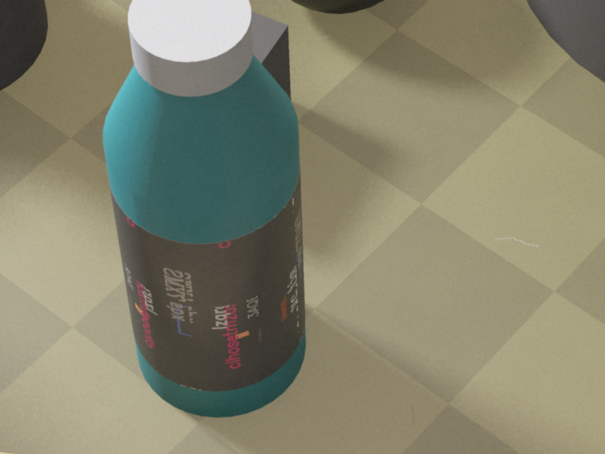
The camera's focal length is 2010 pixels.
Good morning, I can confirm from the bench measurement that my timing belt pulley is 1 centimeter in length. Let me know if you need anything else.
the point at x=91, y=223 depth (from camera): 64 centimeters.
